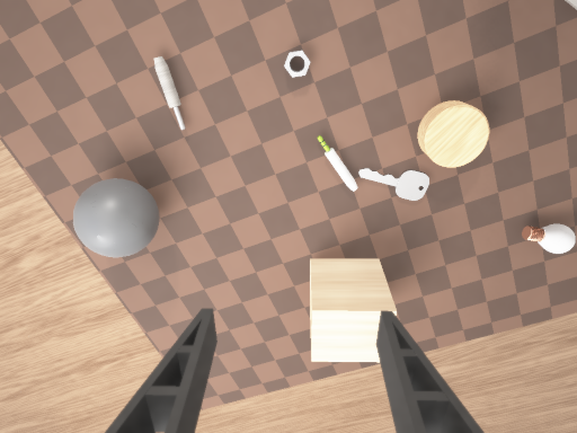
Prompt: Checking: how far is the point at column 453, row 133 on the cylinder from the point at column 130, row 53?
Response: 23.8 cm

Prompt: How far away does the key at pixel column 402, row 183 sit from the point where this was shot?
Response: 30.5 cm

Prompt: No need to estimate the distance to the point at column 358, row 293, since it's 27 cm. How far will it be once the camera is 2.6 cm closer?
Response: 24.4 cm

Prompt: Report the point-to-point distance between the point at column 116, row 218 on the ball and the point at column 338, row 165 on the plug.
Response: 15.4 cm

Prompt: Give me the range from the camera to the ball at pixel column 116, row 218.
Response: 24.4 cm

